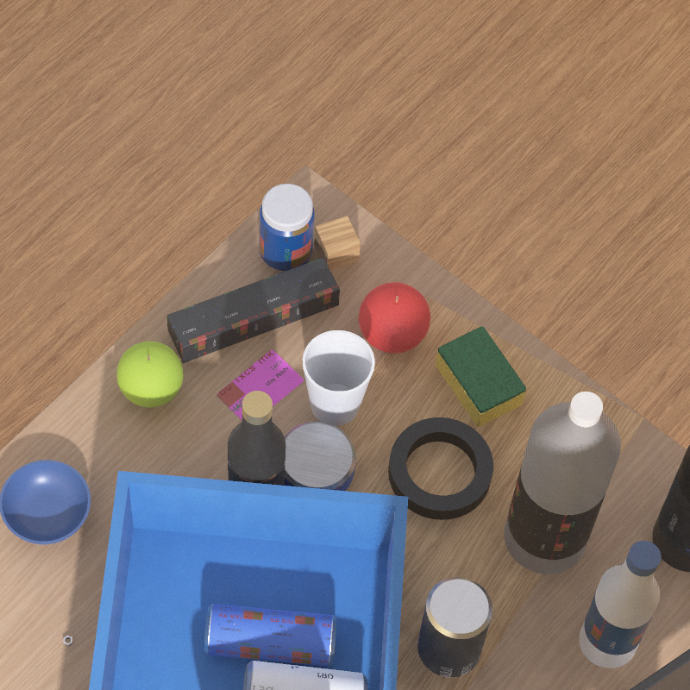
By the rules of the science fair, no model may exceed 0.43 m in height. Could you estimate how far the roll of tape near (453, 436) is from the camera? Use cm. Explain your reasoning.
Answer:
Physical size ≈ 11.1 cm
Endpoints: (390, 455), (490, 481)
Size in pixels = sqrt((490 - 390)^2 + (481 - 455)^2) = 103 px
Focal length ≈ 2120 px
Depth = focal length * physical size / size in pixels = 2120 * 11.1 / 103 = 228.5 cm
